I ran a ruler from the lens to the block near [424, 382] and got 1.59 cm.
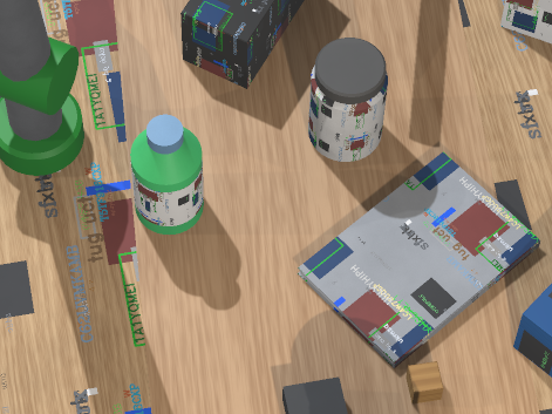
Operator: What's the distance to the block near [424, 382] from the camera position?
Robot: That 1.59 cm doesn't fit this picture. I'd estimate 1.59 m.
